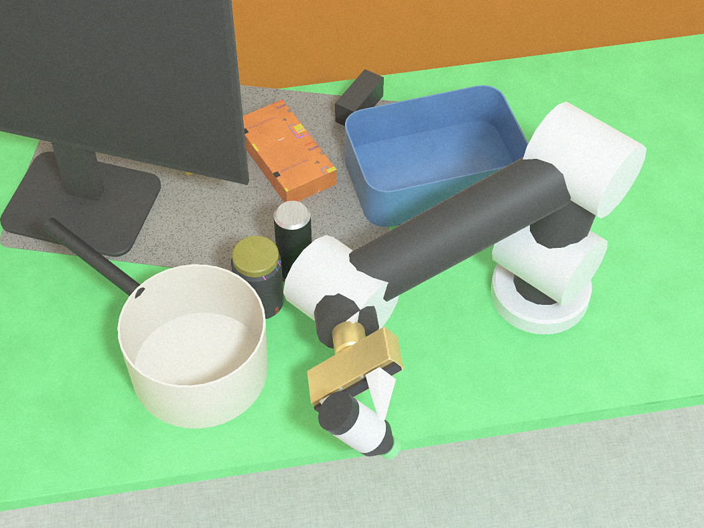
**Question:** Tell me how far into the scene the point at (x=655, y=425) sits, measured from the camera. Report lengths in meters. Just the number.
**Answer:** 2.51

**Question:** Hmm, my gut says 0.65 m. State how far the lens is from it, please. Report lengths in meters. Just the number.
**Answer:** 2.51

